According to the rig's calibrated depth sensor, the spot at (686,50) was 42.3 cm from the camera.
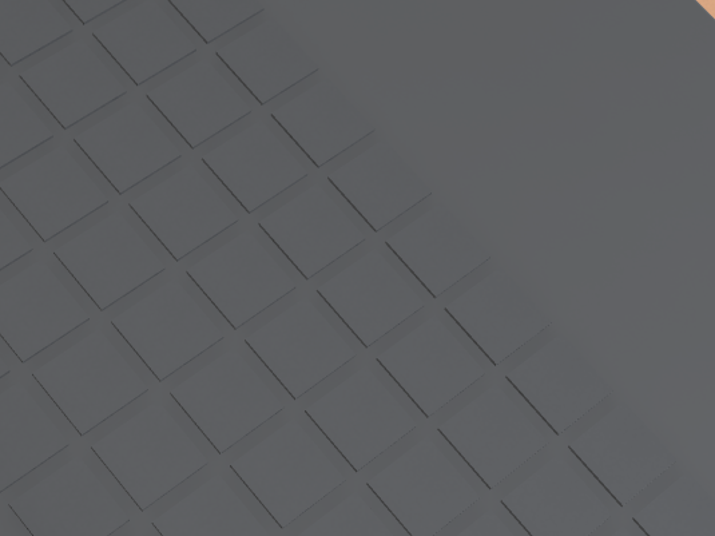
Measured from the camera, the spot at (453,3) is 41.8 cm away.
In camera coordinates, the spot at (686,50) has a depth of 42.3 cm.
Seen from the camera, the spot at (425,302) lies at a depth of 38.2 cm.
